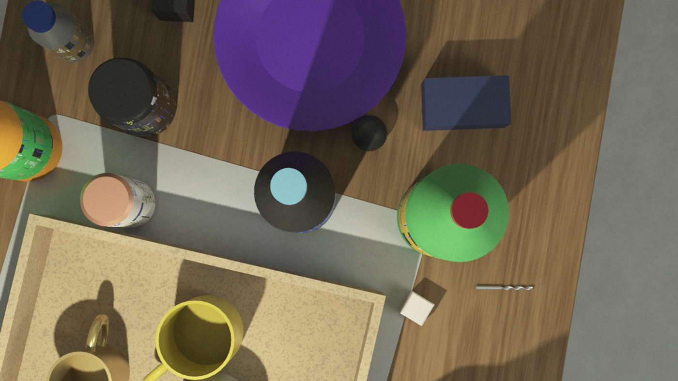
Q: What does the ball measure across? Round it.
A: 4 centimetres
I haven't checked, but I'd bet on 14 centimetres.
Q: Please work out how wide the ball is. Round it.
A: 4 centimetres
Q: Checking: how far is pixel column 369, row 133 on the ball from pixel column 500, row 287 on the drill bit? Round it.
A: 22 centimetres
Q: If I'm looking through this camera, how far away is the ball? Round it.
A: 116 centimetres
